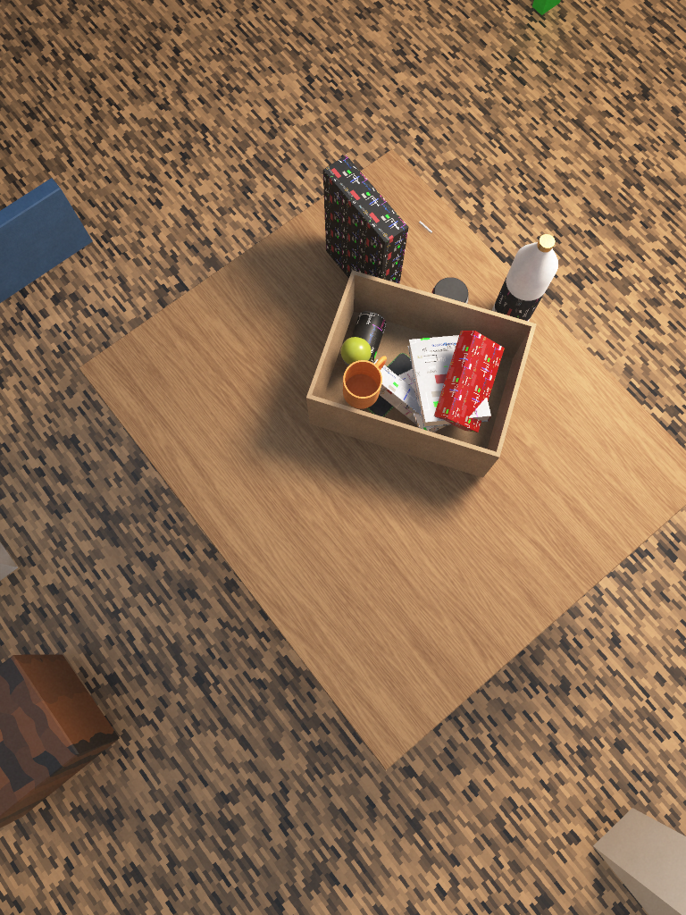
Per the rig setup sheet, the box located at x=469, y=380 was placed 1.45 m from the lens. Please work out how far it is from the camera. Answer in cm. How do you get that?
Depth: about 145.0 cm, as given
No estimate is needed, so the answer is 145.0 cm.
